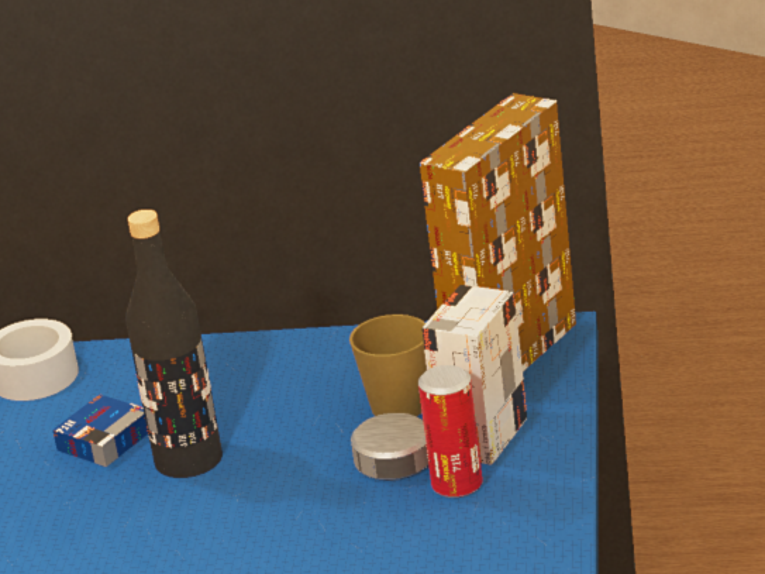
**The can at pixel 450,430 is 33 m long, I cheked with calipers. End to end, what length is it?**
33 m can't be right. It looks like about 0.14 m.

